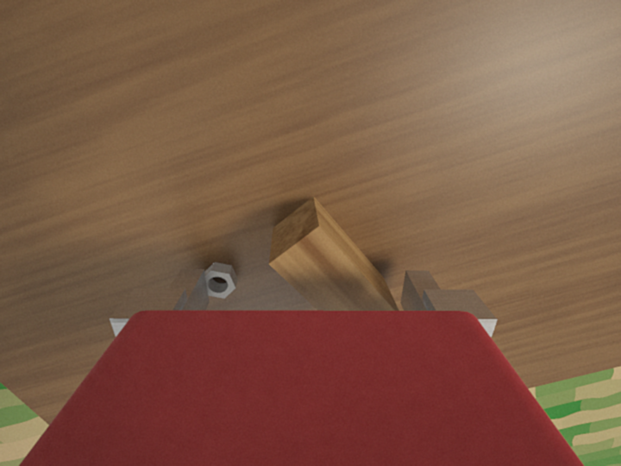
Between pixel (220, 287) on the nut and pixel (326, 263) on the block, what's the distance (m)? around 0.07 meters
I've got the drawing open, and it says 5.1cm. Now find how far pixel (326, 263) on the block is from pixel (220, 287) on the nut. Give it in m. 0.051 meters
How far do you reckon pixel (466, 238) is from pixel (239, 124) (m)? around 0.095 meters
